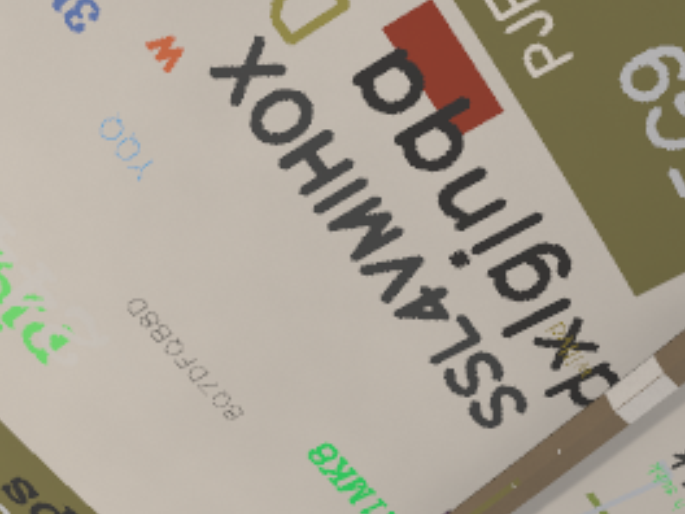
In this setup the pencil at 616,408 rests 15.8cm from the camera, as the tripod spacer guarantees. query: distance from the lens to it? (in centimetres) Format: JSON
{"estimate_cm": 15.8}
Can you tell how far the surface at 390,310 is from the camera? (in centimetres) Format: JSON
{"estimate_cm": 16.3}
